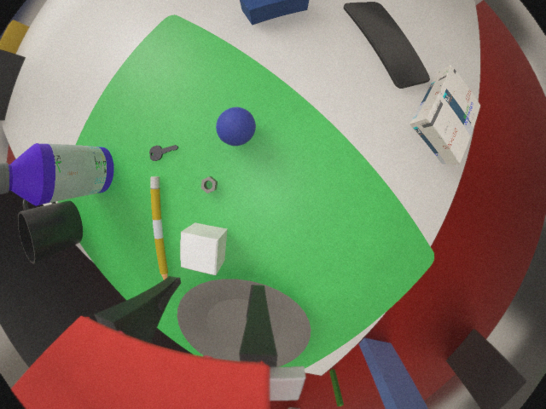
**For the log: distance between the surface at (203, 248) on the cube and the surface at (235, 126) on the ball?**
approximately 12cm

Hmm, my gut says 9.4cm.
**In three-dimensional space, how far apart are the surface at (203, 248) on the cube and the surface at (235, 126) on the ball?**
approximately 12cm

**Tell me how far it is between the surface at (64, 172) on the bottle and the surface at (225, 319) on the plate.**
approximately 27.7cm

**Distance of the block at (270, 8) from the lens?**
approximately 15.8cm

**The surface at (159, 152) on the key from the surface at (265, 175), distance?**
approximately 13.2cm

